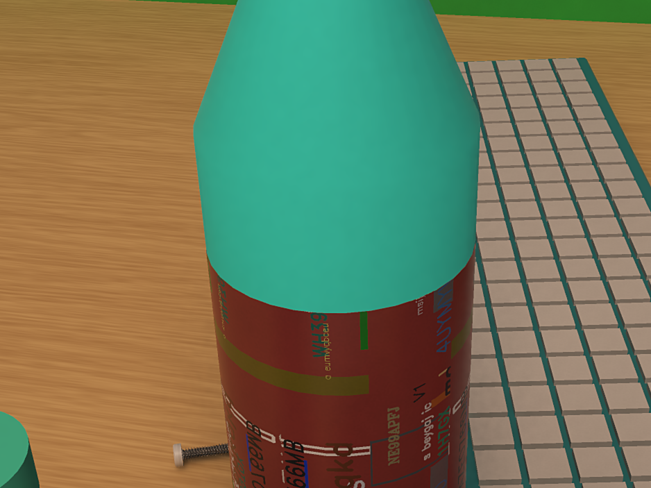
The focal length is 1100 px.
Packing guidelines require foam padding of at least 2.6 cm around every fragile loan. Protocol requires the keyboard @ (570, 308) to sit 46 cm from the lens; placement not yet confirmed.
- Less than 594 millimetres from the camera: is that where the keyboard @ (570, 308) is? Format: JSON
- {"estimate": true}
